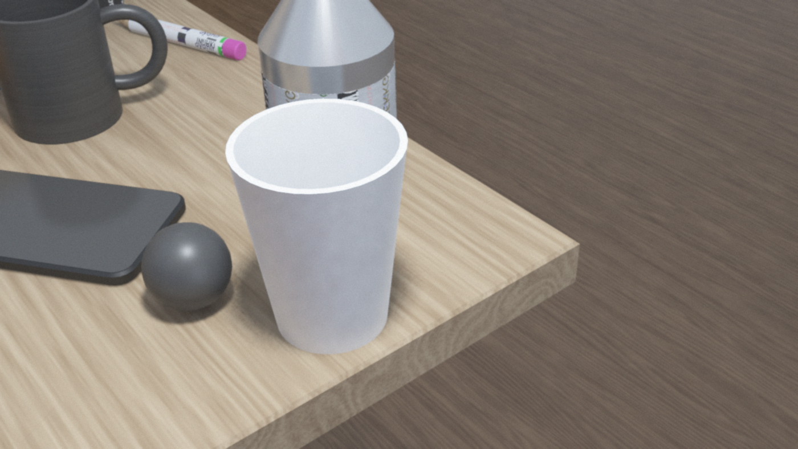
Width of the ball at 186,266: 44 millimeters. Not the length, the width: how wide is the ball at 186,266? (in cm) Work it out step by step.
True size ≈ 4.4 cm (given)
No estimate is needed, so the answer is 4.4 cm.
